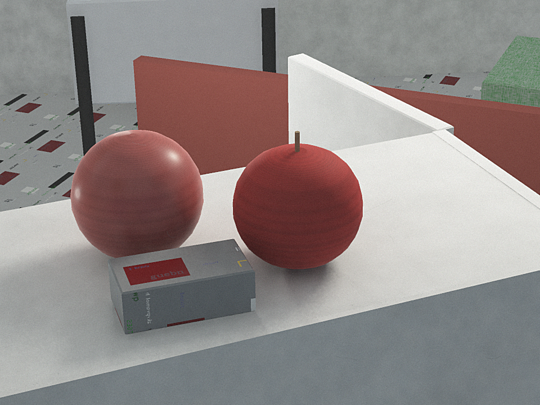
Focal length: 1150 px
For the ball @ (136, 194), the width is 0.065 m.
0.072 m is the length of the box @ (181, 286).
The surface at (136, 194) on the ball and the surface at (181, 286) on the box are 0.056 m apart.
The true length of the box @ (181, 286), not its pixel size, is 0.072 m.
